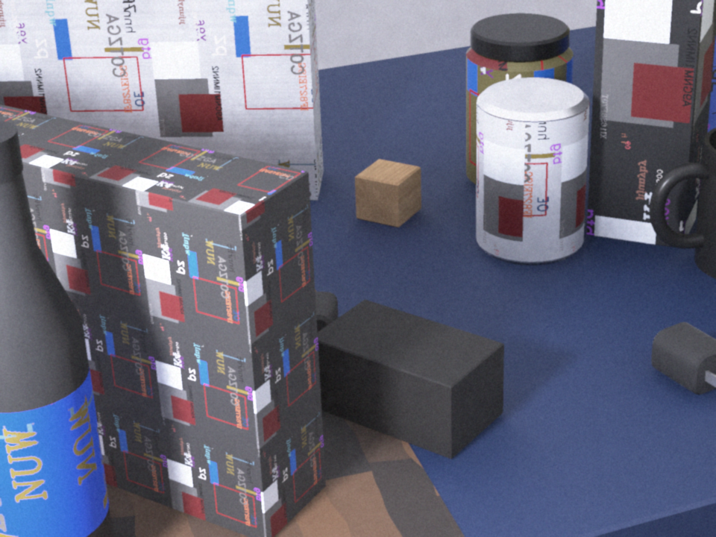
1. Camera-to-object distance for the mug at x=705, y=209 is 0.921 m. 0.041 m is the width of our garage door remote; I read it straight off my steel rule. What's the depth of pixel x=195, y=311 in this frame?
0.657 m
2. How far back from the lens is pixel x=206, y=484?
0.705 m
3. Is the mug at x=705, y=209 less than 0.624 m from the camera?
No
